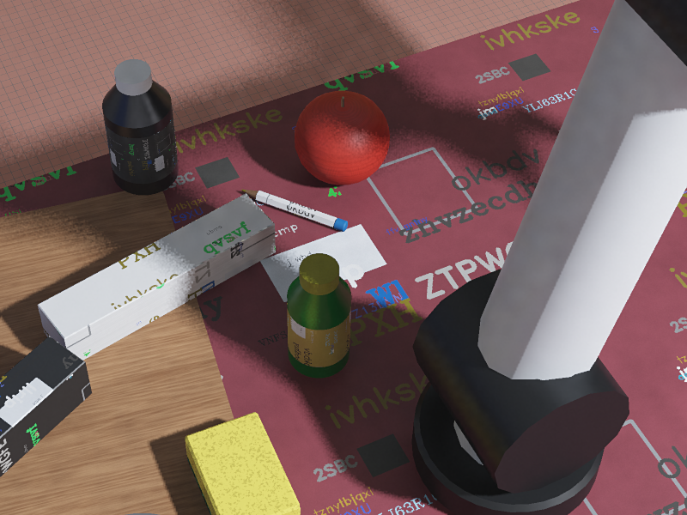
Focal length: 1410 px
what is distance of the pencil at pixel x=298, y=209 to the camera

47.8 in

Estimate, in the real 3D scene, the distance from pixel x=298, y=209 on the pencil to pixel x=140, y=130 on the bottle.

6 in

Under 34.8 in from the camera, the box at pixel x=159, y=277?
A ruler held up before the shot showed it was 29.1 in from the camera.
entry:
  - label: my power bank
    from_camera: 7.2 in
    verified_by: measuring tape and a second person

yes

